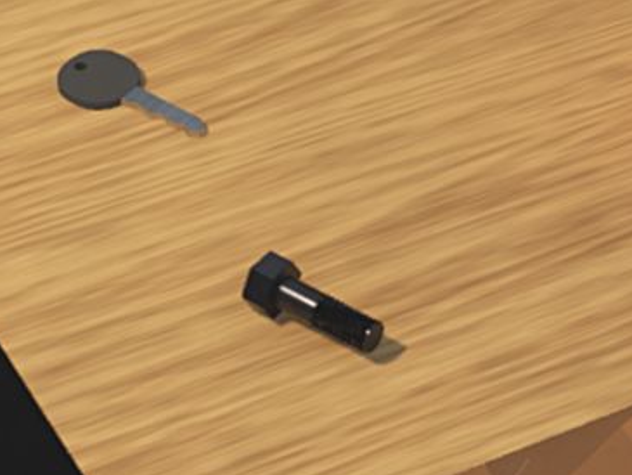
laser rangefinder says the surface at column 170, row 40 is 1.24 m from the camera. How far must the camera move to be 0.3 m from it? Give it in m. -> 0.94 m
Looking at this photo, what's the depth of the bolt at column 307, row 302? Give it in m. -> 1.113 m
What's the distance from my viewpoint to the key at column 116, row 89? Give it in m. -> 1.213 m
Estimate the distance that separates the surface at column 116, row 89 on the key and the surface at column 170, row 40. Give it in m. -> 0.039 m
